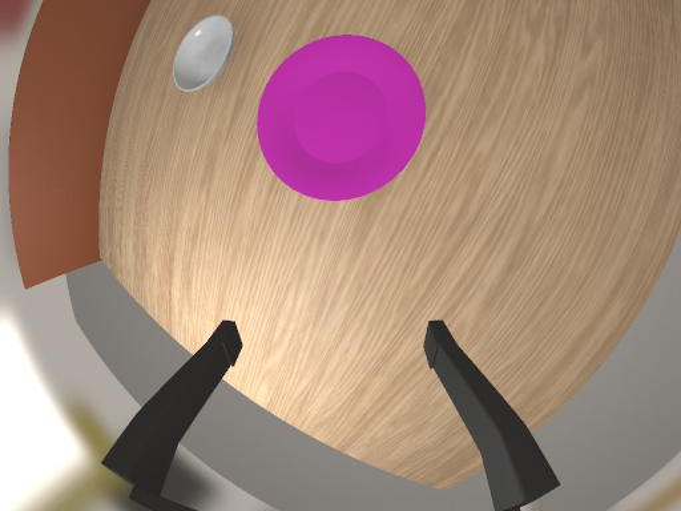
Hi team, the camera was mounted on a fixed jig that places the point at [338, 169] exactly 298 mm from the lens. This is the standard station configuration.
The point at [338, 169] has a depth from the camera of 298 mm.
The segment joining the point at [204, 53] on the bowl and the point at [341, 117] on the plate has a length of 281 mm.
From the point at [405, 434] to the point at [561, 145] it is 487 mm.
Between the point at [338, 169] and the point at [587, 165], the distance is 303 mm.
